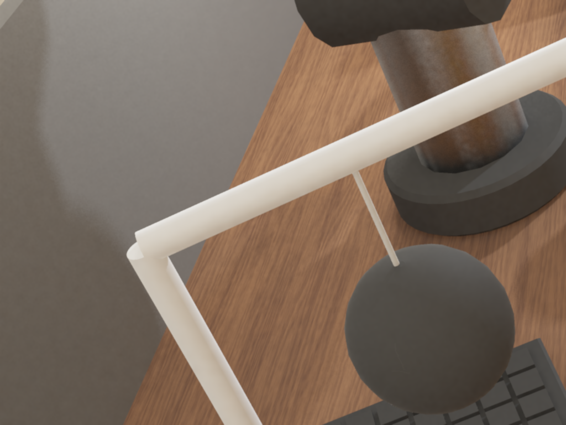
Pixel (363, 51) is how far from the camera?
Roughly 117.4 centimeters.
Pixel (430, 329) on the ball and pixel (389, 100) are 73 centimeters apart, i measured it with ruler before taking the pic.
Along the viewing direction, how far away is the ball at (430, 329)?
Roughly 44.2 centimeters.
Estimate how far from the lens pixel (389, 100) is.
Roughly 115.8 centimeters.
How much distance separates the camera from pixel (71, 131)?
Roughly 93.5 centimeters.
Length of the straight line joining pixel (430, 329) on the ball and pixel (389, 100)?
73 centimeters.
